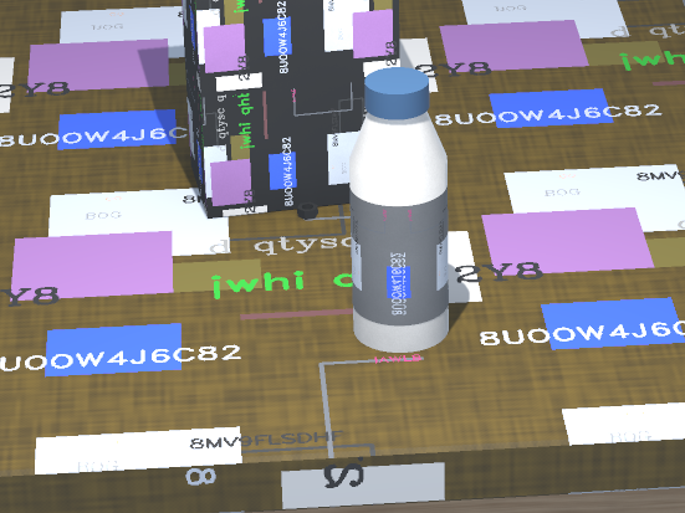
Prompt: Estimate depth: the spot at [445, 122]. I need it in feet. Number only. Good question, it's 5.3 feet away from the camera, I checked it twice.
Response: 5.3

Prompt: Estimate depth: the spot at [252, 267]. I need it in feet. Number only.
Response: 4.8

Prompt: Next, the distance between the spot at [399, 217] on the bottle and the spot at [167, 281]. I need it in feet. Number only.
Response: 0.5

